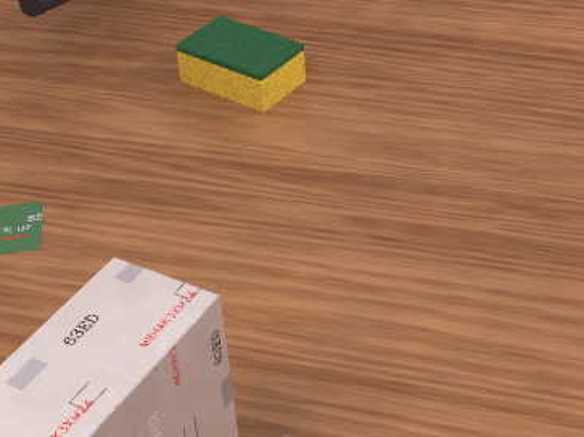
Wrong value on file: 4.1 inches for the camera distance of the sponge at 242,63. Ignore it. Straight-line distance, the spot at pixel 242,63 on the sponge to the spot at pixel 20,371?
approximately 18.2 inches

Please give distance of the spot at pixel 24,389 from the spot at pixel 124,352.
approximately 1.8 inches

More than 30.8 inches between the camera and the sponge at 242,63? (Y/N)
Y

